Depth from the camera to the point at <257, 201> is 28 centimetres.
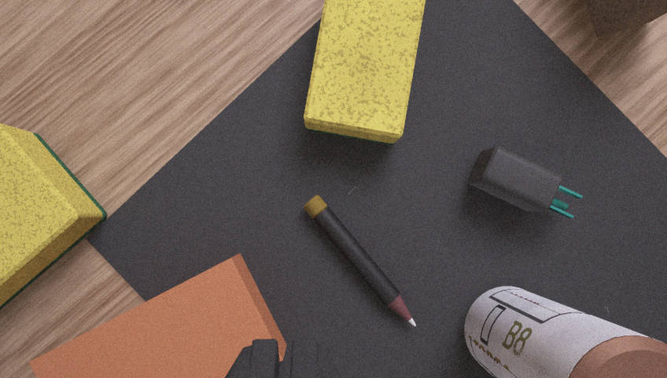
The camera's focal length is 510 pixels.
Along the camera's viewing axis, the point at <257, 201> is 28 centimetres out.
